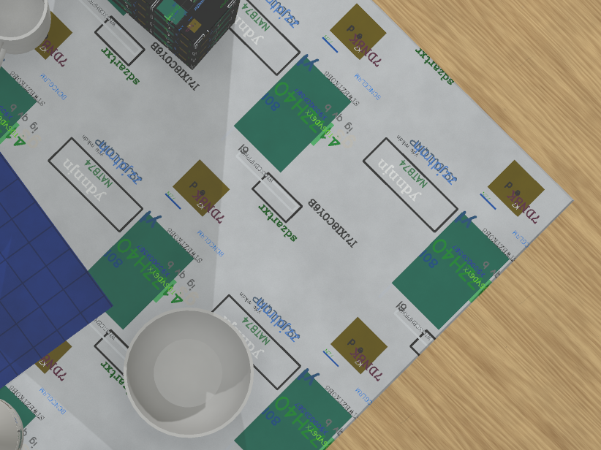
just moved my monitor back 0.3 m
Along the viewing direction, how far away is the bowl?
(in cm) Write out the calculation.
Real size ≈ 12.6 cm
Edge pixels: (123, 372), (253, 372)
Size in the image = 253 − 123 = 130 px
Focal length ≈ 2970 px
Distance = focal length × real size / size in the image = 2970 × 12.6 / 130 = 287.9 cm
